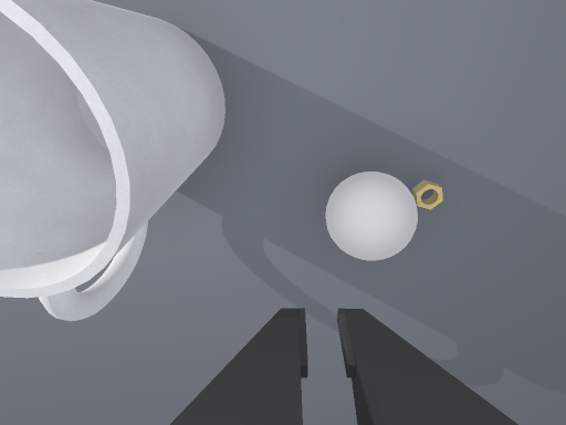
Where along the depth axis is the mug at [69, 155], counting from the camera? 145 millimetres
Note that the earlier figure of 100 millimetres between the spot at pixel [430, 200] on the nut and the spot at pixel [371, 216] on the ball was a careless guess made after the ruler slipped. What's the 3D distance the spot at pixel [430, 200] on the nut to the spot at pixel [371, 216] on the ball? 55 millimetres
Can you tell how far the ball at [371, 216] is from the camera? 137 millimetres
